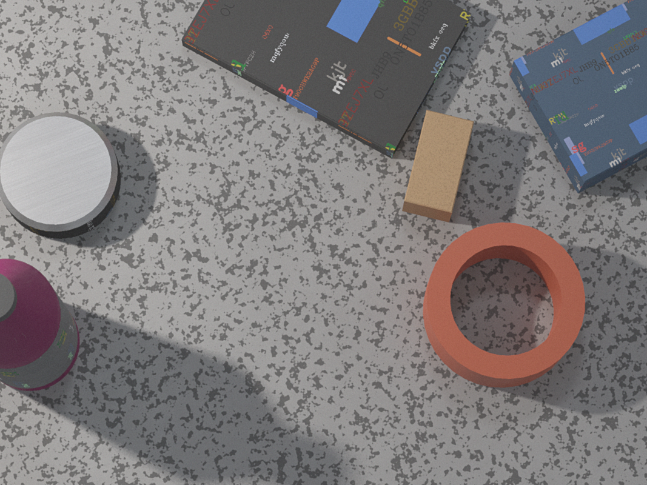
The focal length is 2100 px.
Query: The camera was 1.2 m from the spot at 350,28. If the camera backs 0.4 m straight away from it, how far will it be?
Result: 1.6 m
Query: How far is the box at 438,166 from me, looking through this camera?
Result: 1.17 m
